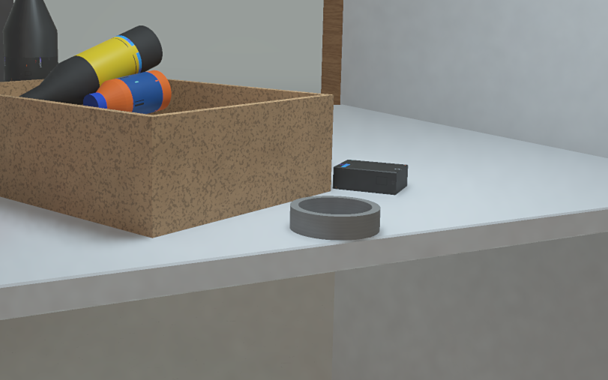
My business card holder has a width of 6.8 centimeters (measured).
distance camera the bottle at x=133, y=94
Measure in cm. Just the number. 106.1
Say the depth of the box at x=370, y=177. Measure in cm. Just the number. 107
